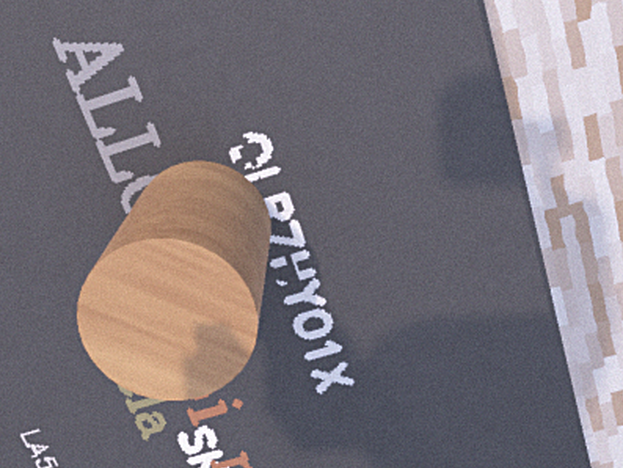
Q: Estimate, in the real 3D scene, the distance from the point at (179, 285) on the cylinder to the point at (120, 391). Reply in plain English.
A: Looks like 9.4 centimeters.
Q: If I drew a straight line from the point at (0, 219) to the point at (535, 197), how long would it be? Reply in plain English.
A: Just about 72.6 centimeters.
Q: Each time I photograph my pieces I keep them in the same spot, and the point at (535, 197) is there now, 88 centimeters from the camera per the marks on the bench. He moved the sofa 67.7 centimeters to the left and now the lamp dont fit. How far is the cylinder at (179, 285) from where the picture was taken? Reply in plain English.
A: 17.4 centimeters from the camera.
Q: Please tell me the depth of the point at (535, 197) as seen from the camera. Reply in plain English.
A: 88 centimeters from the camera.
